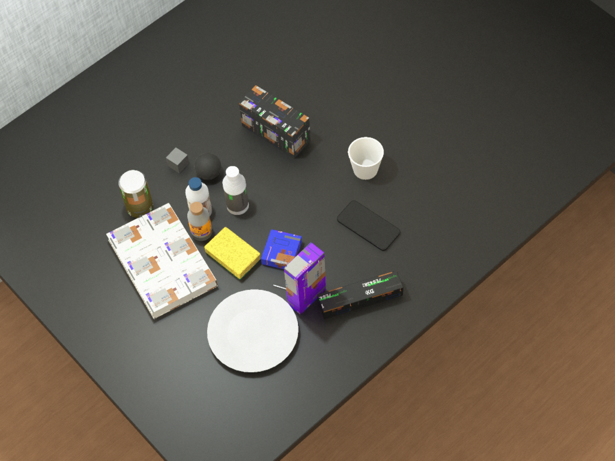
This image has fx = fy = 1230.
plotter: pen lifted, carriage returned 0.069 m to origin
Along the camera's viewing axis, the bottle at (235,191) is 2.9 m out.
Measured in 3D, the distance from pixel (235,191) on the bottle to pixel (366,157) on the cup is 0.4 m.
